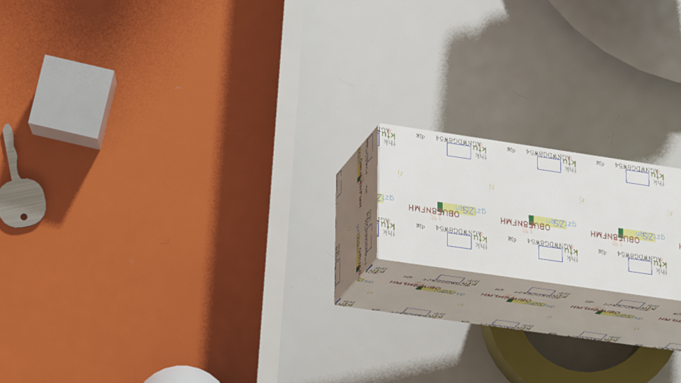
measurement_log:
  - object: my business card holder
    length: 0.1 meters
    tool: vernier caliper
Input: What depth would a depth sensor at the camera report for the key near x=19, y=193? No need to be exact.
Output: ~1.7 meters
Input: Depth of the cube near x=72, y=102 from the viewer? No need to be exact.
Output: ~1.7 meters
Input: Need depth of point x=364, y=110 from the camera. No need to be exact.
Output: ~1.7 meters
